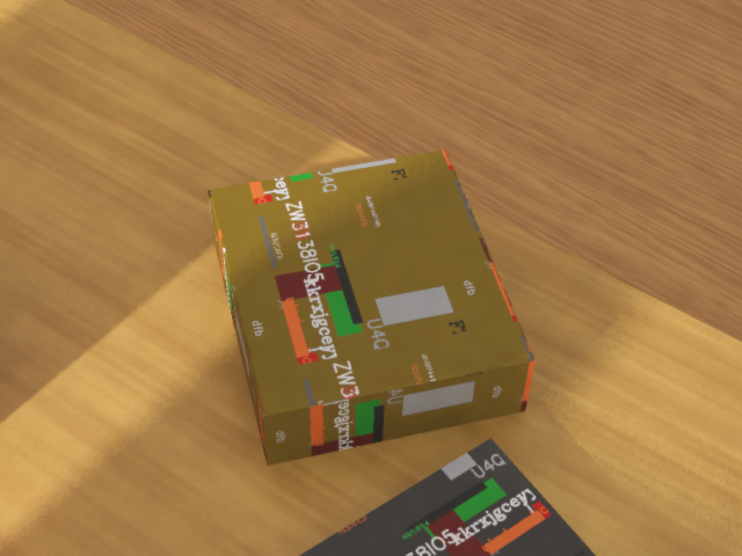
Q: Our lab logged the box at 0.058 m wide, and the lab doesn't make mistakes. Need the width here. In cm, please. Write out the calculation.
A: Actual span = 5.8 cm (given)
So the width is 5.8 cm.
